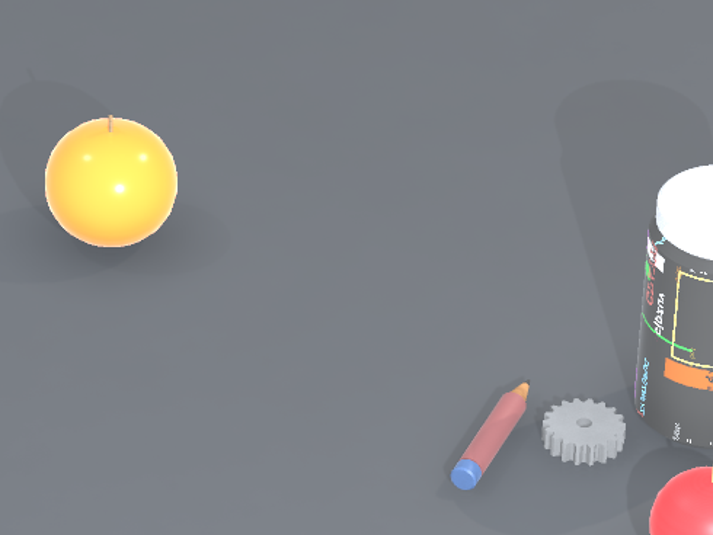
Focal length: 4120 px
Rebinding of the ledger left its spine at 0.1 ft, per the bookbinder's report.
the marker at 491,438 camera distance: 7.3 ft.
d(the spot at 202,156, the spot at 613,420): 1.2 ft.
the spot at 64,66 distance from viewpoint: 8.3 ft.
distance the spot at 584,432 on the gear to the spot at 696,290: 0.4 ft.
